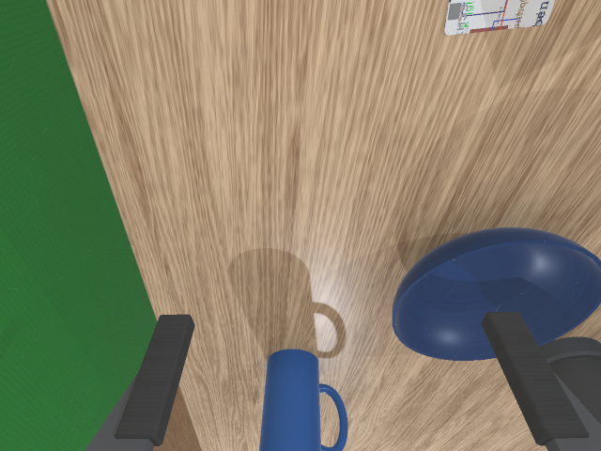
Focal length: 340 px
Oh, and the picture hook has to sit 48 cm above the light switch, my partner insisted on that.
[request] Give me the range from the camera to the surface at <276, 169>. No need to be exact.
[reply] 24 cm.
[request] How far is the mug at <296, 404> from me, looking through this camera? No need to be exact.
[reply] 36 cm.
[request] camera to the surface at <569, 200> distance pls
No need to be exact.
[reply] 26 cm.
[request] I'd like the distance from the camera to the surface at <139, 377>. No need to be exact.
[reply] 10 cm.
